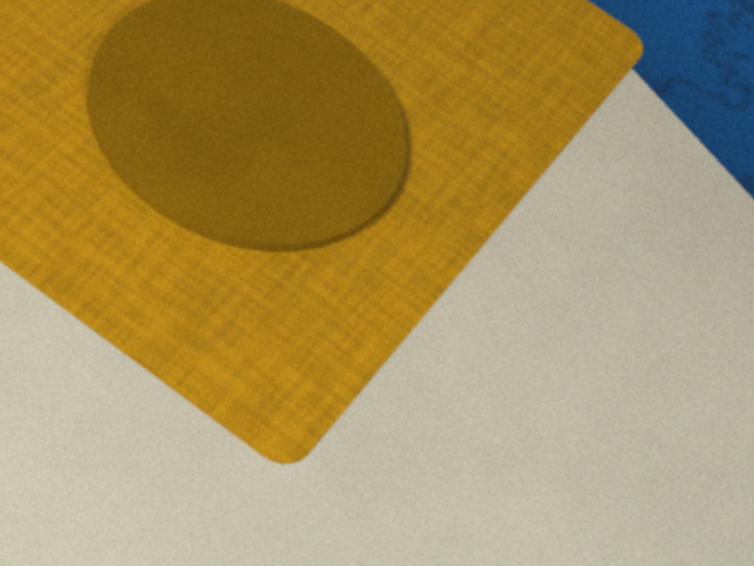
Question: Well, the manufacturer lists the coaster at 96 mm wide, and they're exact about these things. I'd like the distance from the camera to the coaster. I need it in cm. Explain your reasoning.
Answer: Physical span ≈ 9.6 cm (as stated)
Endpoints: (94, 55), (397, 185)
Apparent span = sqrt((397 - 94)^2 + (185 - 55)^2) = 330 px
Focal length ≈ 2460 px
Depth = focal length * physical span / apparent span = 2460 * 9.6 / 330 = 71.6 cm
